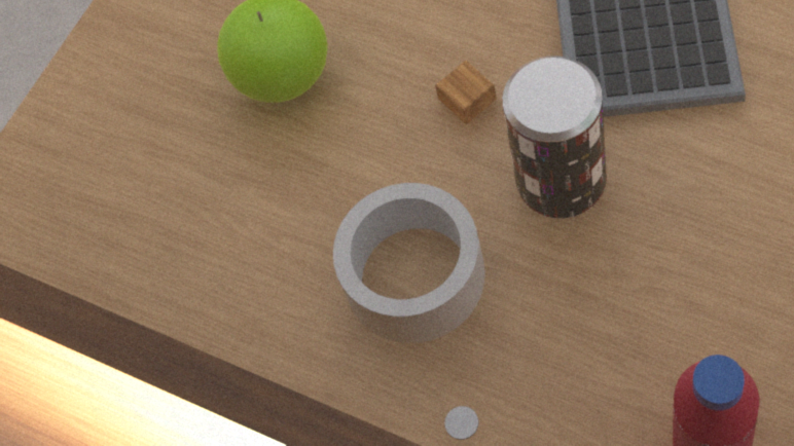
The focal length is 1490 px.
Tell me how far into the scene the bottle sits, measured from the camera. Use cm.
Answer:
~87.3cm
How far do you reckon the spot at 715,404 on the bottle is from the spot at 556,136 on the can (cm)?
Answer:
~20.1cm
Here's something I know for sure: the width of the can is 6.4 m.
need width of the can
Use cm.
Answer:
I think there's been a mix-up: it looks like 6.4cm, not 6.4 m.
